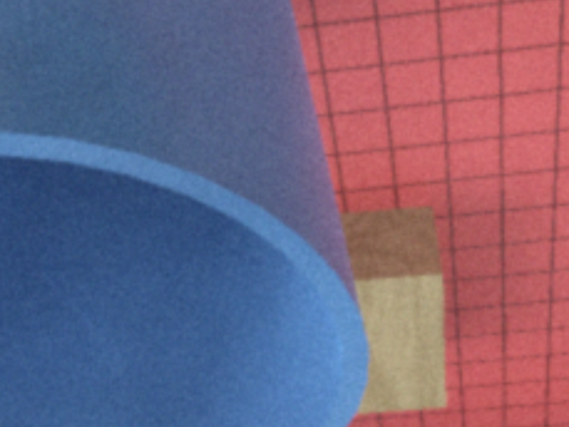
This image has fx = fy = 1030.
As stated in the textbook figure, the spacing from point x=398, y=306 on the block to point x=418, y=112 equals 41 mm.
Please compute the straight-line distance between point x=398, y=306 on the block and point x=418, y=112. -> 41 mm.
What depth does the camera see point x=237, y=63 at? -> 108 mm.
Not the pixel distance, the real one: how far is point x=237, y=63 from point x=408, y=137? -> 98 mm.
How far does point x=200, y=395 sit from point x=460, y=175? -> 90 mm.
